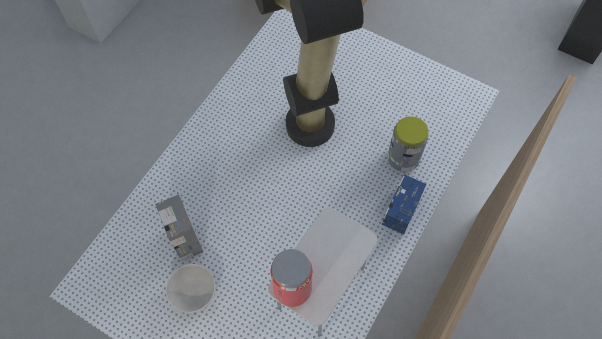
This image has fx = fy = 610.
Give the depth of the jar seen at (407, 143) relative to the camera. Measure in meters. 1.522
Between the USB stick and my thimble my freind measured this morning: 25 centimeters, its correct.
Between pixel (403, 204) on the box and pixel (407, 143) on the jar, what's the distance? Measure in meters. 0.152
